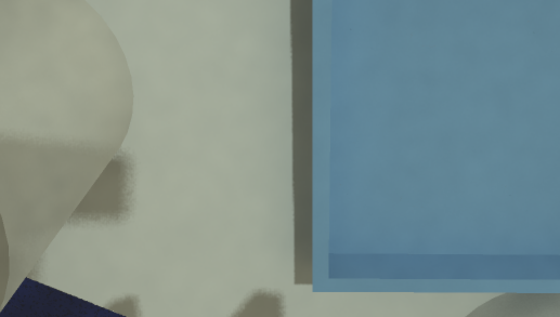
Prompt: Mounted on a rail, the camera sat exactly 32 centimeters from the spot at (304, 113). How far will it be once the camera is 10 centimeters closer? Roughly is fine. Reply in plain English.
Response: Going by the figure you gave, it's 22 centimeters.

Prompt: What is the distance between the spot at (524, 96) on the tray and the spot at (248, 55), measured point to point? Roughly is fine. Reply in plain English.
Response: It comes to 13 centimeters.

